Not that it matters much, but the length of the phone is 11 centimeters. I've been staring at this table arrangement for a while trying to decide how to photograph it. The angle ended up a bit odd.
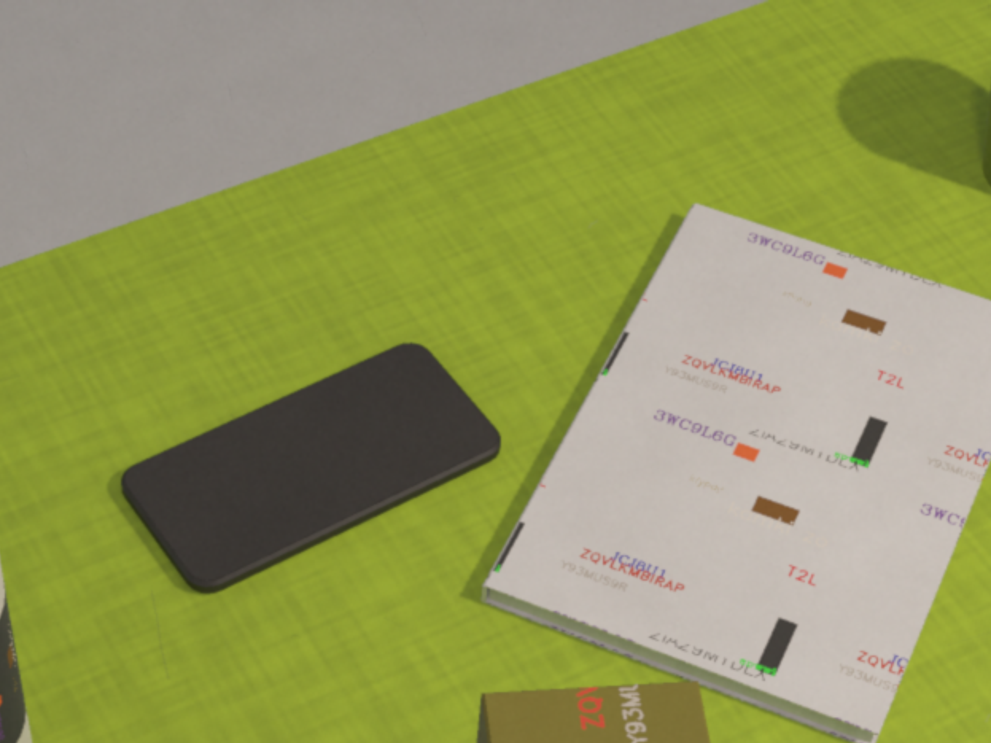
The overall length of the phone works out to 11 centimeters.
